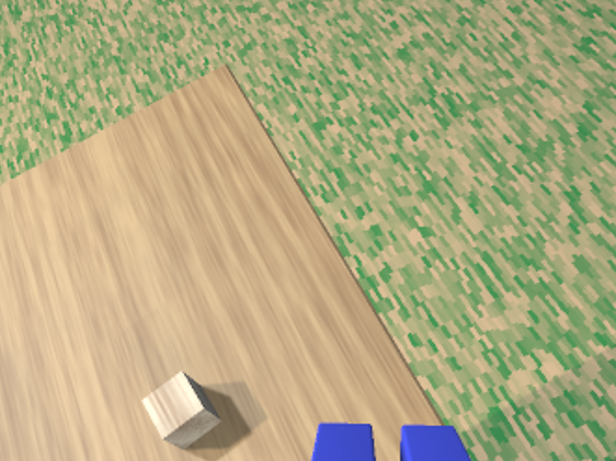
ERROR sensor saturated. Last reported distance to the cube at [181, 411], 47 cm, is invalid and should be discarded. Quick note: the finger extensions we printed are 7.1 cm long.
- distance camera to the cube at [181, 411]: 37.4 cm
